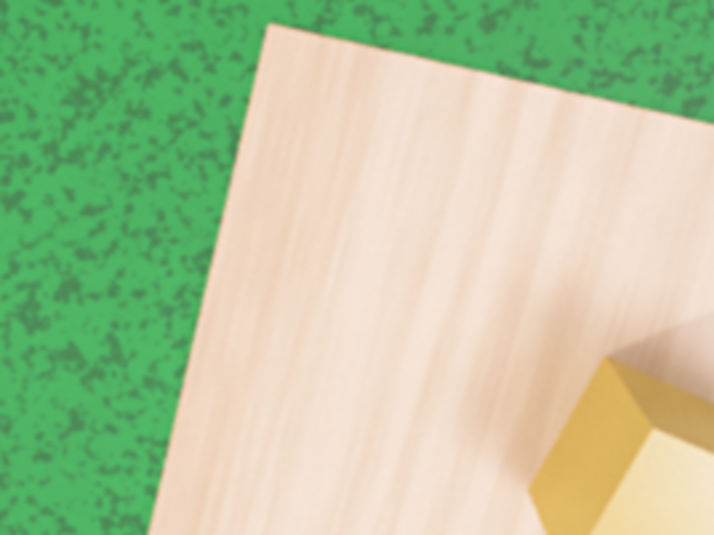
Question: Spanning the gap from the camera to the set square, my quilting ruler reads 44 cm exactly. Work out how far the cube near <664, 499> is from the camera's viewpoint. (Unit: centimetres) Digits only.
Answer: 38.1

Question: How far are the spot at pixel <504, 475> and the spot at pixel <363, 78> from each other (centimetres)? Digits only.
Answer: 13.2

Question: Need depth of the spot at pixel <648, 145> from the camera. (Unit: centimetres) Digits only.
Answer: 39.9

